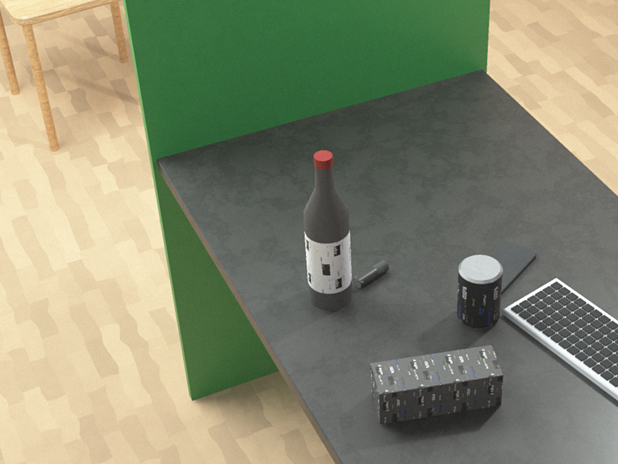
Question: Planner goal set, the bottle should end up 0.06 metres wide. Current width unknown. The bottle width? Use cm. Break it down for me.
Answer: Depth ≈ 203.2 cm
Edge pixels: (305, 231), (349, 229)
Size in pixels = √((349 - 305)² + (231 - 229)²) = 44 px
Focal length ≈ 1220 px
True size = depth × size in pixels / focal length = 203.2 × 44 / 1220 = 7.3 cm
